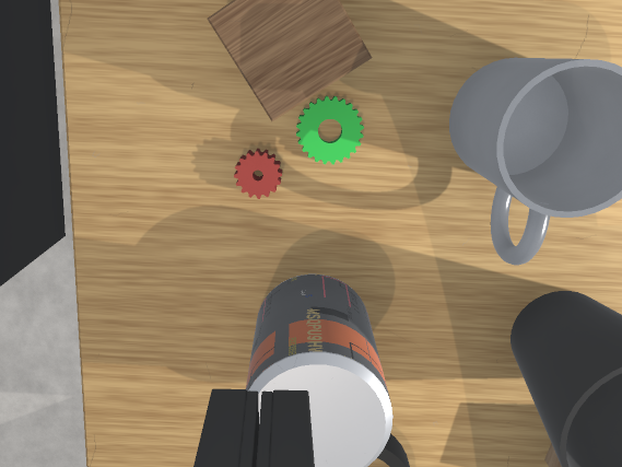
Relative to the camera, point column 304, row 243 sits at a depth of 37 centimetres.
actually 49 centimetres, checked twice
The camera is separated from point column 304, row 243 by 49 centimetres.
